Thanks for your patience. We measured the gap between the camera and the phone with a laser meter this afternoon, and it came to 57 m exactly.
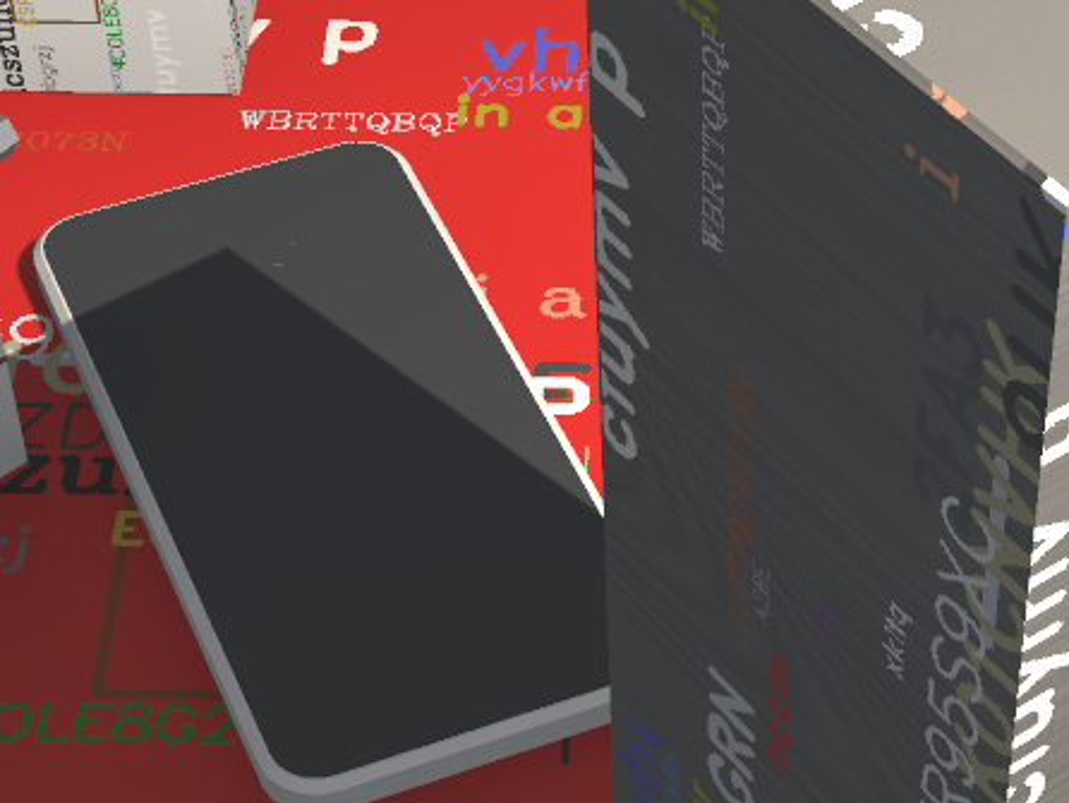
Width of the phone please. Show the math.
57 m can't be right, so I'll go by the picture.
Depth ~ 56.8 cm
Edge pixels: (159, 550), (534, 383)
Size in the image = sqrt((534 - 159)**2 + (550 - 383)**2) = 411 px
Focal length ~ 3380 px
Actual size = depth * size in the image / focal length = 56.8 * 411 / 3380 = 6.9 cm
